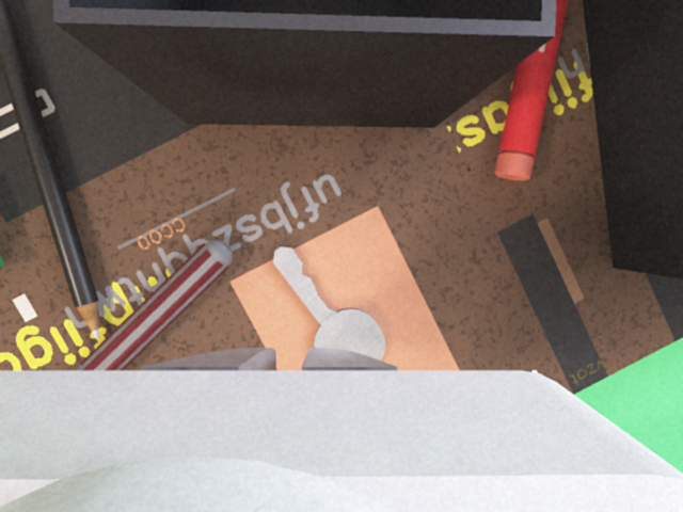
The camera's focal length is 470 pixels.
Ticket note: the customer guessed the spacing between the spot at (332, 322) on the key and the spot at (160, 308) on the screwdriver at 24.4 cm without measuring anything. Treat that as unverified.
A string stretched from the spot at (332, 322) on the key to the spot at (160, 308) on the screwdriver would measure 6.2 cm.
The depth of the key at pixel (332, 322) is 17.9 cm.
